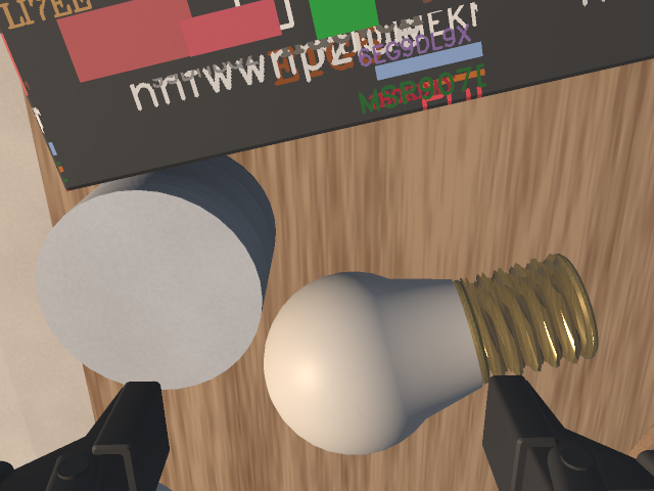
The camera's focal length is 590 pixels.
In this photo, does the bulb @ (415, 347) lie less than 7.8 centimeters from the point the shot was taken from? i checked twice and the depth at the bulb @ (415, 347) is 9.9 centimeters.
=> No.
